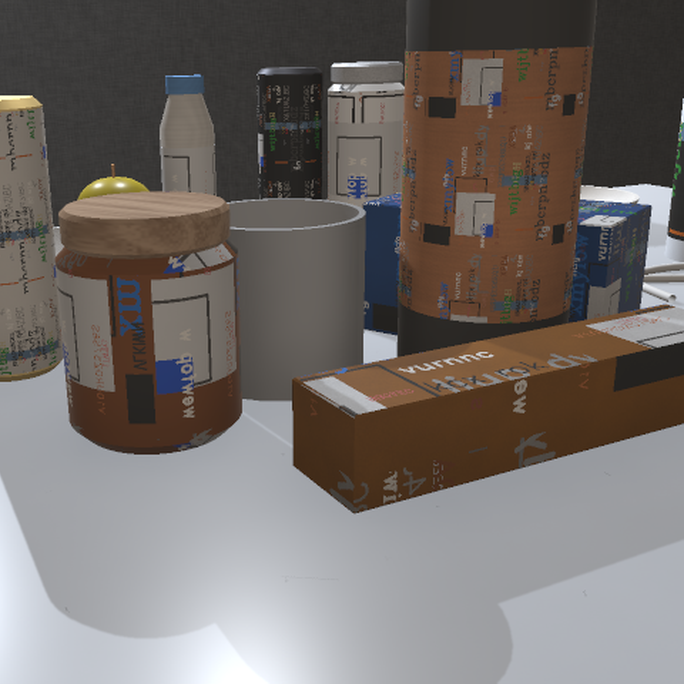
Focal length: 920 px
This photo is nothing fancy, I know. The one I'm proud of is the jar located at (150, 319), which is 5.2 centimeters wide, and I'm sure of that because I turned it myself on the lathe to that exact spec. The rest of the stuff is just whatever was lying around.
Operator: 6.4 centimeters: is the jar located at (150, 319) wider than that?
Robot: no
